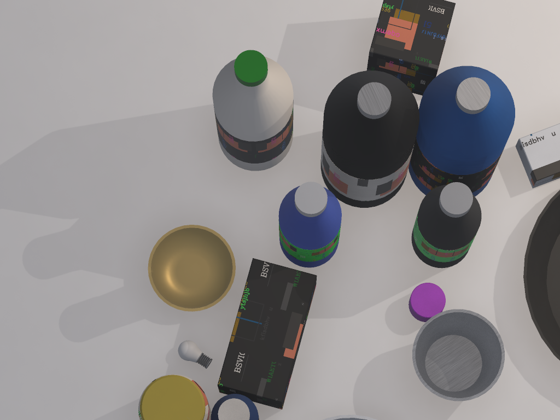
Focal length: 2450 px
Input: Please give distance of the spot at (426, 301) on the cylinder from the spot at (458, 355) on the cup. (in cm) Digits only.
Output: 7
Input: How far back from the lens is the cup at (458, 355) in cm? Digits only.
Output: 244
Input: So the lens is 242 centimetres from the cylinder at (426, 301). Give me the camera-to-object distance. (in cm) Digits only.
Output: 242
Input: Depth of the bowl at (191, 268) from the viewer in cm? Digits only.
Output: 246
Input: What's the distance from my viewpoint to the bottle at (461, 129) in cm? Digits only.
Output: 221
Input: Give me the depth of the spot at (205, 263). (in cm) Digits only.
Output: 246
